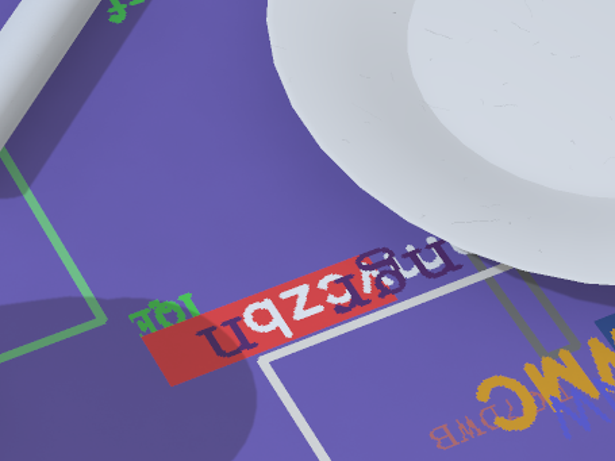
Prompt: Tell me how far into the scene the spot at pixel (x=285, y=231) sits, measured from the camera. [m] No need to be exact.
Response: 1.02

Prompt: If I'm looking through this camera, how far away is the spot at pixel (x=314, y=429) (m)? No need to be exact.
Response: 0.97

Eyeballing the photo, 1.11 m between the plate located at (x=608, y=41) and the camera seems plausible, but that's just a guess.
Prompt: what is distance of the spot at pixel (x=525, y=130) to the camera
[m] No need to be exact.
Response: 1.06

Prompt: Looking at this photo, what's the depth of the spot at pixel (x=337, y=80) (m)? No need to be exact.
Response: 1.05

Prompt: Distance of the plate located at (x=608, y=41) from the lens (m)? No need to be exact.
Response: 1.09

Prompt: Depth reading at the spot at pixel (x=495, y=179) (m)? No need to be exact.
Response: 1.04

